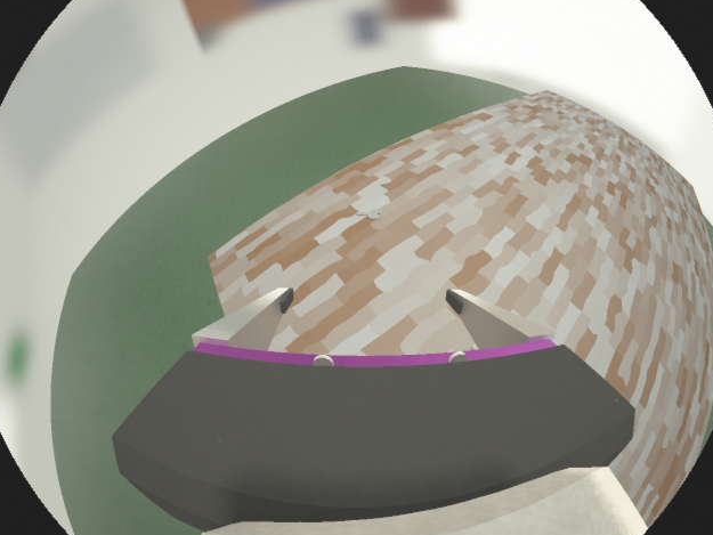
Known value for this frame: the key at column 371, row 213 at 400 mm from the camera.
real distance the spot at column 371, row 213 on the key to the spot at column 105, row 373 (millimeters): 2310
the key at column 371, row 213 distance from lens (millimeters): 400
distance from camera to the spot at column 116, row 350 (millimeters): 1152
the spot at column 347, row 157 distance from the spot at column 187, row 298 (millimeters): 1549
